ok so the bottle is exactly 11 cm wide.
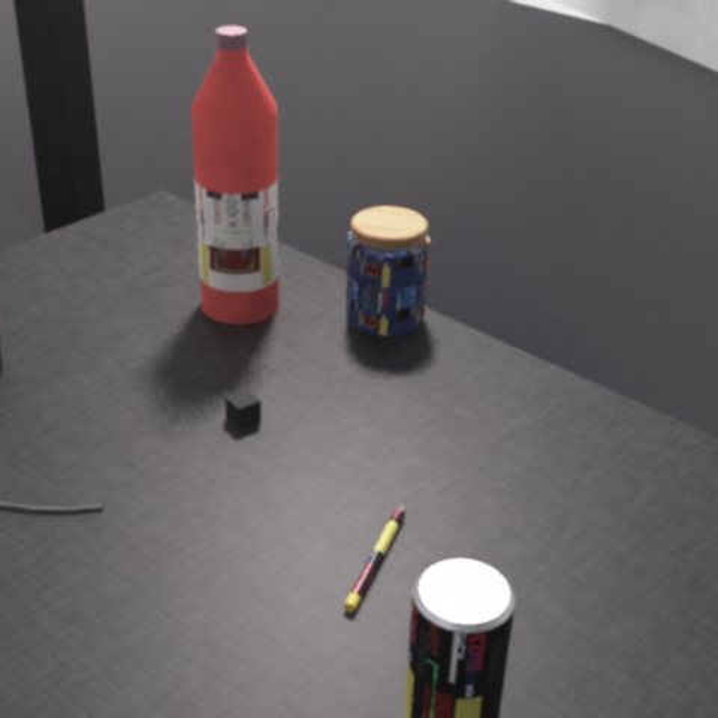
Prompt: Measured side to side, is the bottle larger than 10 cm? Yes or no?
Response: yes

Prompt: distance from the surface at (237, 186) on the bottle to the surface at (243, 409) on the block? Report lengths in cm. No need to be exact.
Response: 31 cm

